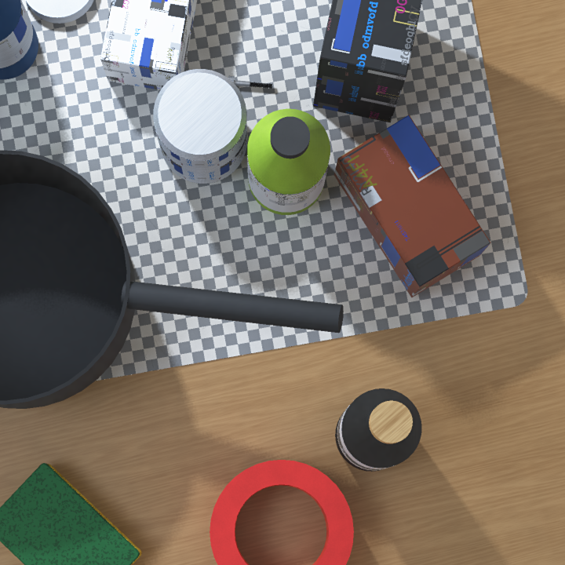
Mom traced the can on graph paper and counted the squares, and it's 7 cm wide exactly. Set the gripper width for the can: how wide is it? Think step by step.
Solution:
Physical size = 7.0 cm (your figure)
No estimate is needed, so the answer is 7.0 cm.
